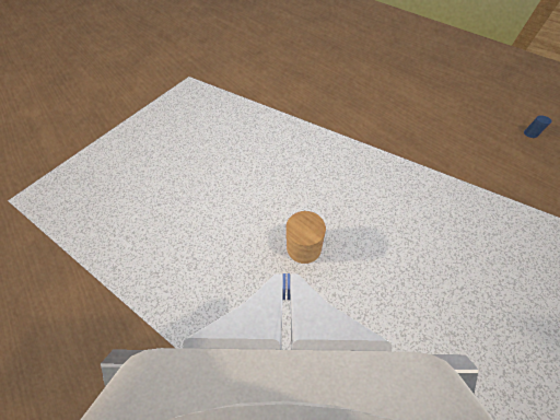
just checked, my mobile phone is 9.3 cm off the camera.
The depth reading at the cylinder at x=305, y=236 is 22.3 cm.
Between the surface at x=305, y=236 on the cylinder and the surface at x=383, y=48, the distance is 42.6 cm.
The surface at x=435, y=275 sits 24 cm from the camera.
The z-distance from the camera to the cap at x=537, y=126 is 32.1 cm.
